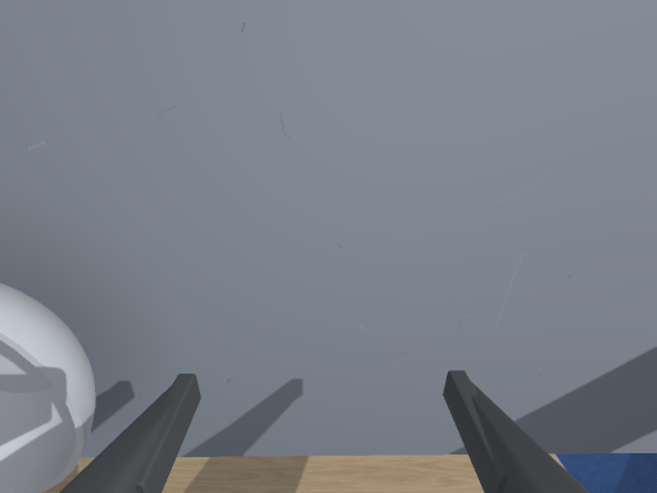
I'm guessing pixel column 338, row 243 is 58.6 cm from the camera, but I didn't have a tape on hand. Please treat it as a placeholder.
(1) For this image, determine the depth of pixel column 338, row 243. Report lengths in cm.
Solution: about 14.2 cm
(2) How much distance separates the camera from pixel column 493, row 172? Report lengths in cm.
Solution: about 13.1 cm
